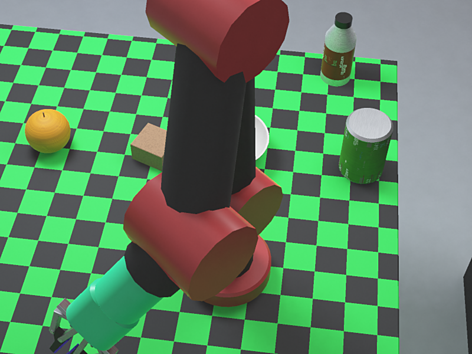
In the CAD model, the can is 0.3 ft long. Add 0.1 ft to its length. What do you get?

0.4 ft

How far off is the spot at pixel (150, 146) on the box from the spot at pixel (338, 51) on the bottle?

0.9 ft

